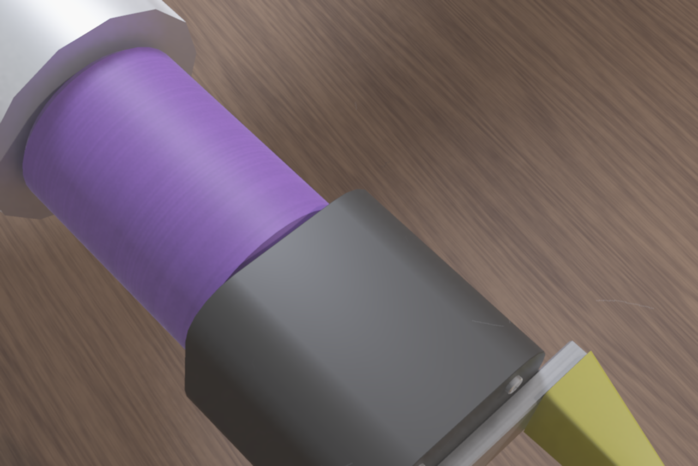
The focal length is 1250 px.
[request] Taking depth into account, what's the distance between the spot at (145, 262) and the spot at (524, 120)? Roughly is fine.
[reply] 23 cm.
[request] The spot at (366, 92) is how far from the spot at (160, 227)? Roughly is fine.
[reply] 22 cm.
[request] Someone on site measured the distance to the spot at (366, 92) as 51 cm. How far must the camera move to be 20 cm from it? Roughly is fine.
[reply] 31 cm.
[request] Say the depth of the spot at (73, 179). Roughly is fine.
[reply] 32 cm.
